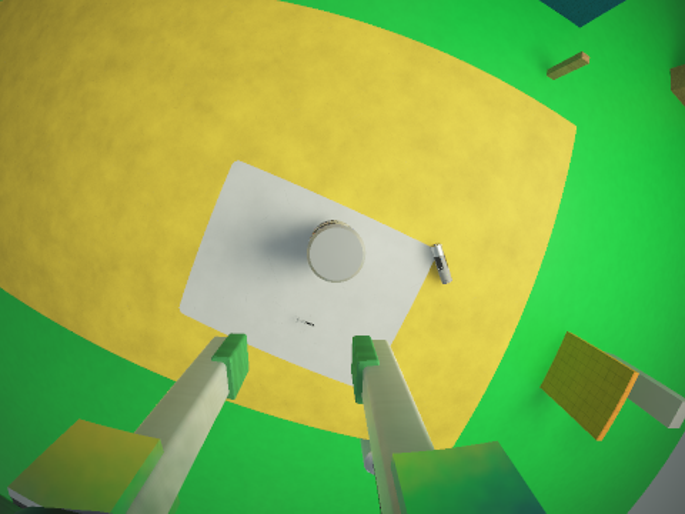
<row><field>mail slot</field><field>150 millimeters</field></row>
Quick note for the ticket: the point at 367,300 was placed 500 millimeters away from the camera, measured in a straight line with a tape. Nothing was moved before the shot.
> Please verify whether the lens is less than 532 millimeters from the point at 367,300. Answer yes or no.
yes
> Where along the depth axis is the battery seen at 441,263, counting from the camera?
480 millimeters
